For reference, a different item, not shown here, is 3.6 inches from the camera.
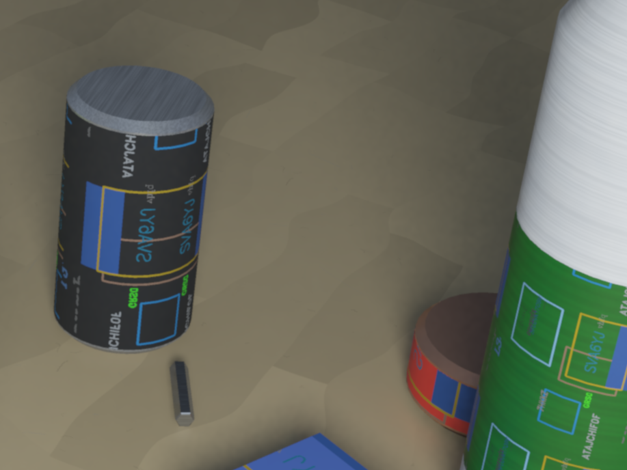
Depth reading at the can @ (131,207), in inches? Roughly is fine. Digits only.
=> 29
